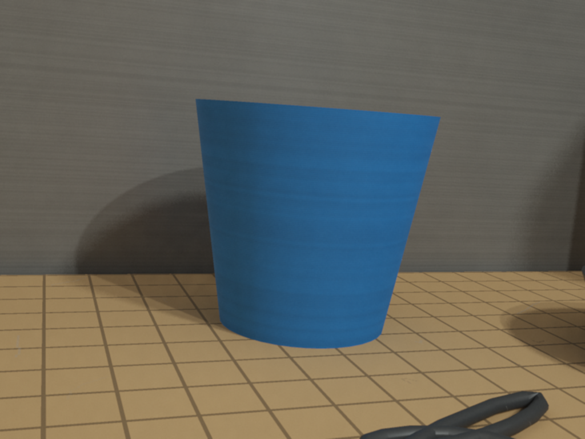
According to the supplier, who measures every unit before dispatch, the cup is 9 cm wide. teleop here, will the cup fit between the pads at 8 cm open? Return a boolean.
False
